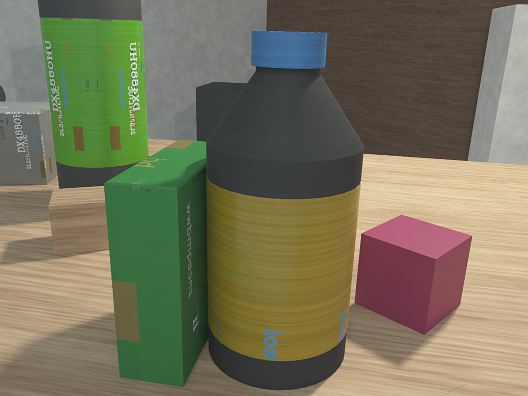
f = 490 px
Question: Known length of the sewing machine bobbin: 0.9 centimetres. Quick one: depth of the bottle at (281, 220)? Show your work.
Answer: Real size ≈ 14.6 cm
Endpoints: (278, 390), (288, 31)
Size in the image = √((288 − 278)² + (390 − 31)²) = 359 px
Depth = focal length × real size ÷ size in the image = 490 × 14.6 ÷ 359 = 19.9 cm
